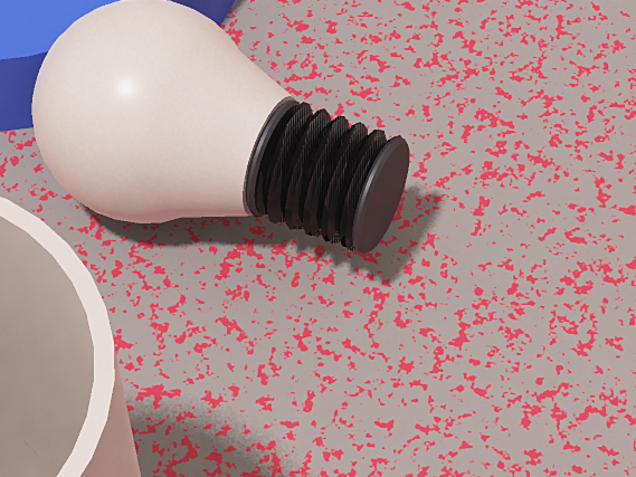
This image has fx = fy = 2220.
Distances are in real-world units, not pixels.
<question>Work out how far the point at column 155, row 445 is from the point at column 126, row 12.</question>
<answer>That's roughly 3 in.</answer>
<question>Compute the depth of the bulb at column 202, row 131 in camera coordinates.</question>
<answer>Somewhere near 17 in.</answer>
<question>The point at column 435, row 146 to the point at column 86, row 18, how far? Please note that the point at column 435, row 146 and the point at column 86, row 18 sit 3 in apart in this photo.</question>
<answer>The answer is 3 in.</answer>
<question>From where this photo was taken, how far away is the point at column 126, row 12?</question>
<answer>16 in.</answer>
